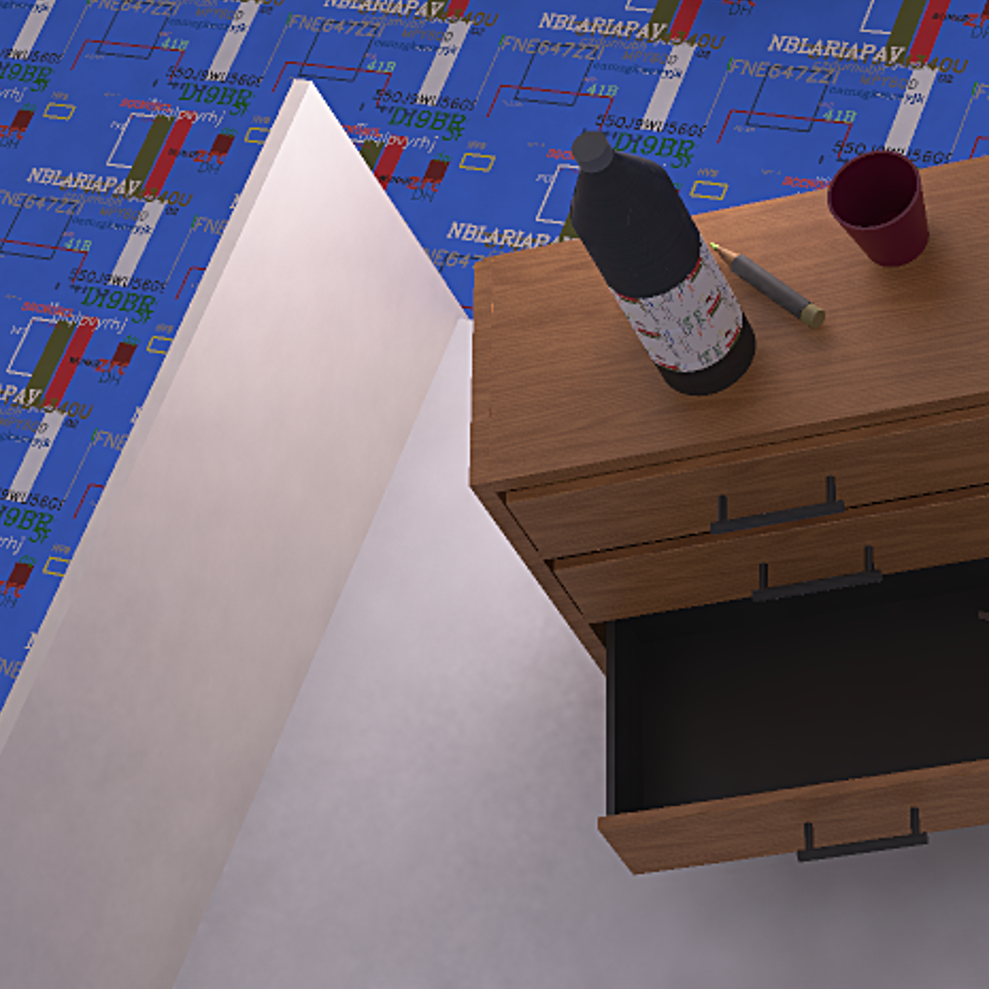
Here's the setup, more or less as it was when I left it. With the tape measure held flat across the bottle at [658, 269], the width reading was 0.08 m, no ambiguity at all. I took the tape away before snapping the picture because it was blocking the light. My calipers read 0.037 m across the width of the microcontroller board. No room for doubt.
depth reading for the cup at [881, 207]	2.9 m
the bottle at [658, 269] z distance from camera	2.73 m
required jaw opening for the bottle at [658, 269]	0.08 m
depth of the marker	2.89 m
